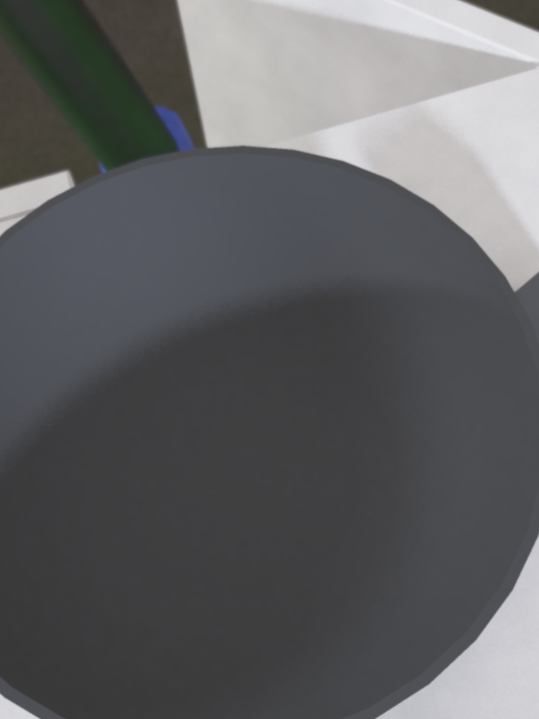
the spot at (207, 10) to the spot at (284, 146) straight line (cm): 13.5
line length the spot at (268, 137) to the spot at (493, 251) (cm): 21.7
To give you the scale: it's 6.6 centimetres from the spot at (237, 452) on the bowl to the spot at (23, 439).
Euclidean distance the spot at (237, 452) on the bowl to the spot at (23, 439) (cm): 6.6
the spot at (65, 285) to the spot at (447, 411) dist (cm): 12.5
